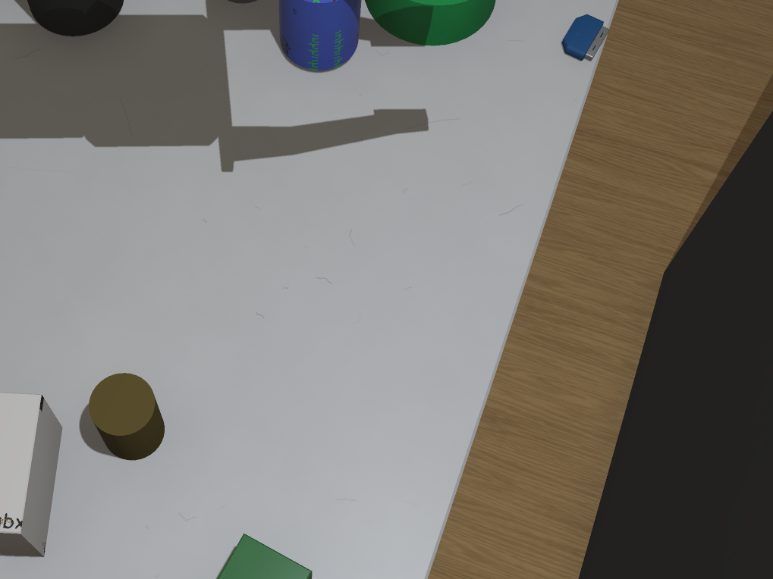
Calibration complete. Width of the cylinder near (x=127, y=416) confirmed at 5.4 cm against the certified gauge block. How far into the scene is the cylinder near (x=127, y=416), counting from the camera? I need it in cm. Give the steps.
Physical size ≈ 5.4 cm (as stated)
Edges: (98, 431), (156, 402)
Size in the image = √((156 - 98)² + (431 - 402)²) = 65 px
Focal length ≈ 1140 px
Distance from the camera = focal length · physical size / size in the image = 1140 · 5.4 / 65 = 94.7 cm
